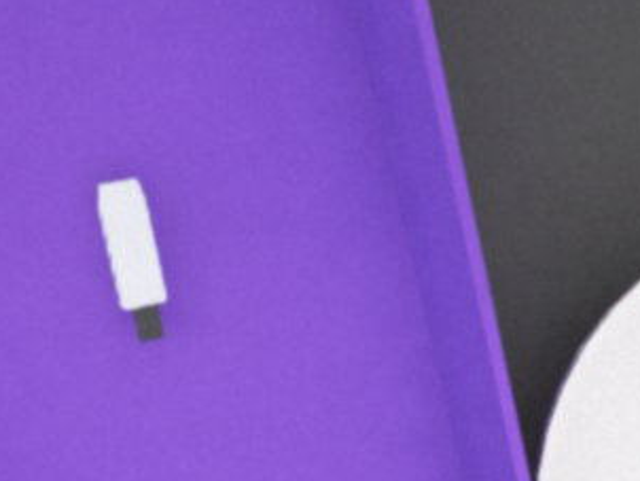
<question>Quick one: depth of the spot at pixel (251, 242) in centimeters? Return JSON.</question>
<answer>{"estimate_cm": 29}</answer>
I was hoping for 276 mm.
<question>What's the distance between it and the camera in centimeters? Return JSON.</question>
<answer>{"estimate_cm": 29}</answer>
